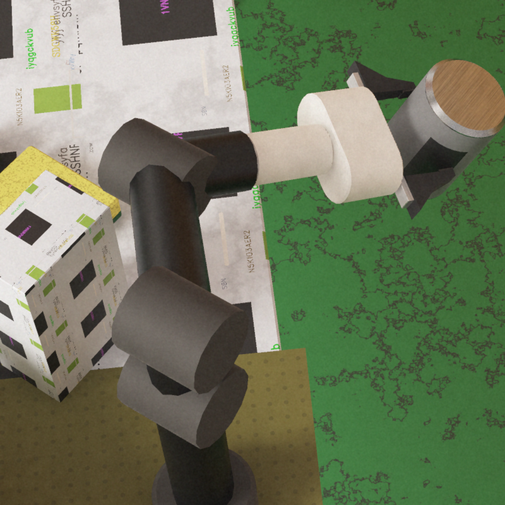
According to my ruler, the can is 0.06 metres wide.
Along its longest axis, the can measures 0.09 metres.
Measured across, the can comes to 0.06 metres.
